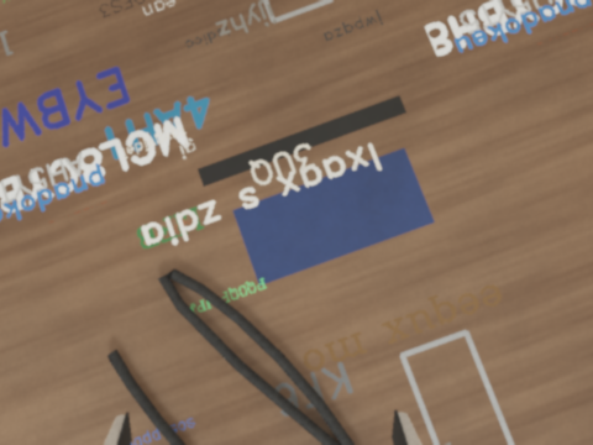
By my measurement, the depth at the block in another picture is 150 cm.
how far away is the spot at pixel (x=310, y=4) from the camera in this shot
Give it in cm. 20.9 centimeters.
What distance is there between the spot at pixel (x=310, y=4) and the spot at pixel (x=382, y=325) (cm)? 11.2 centimeters.
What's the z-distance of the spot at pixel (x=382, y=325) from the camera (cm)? 19.5 centimeters.
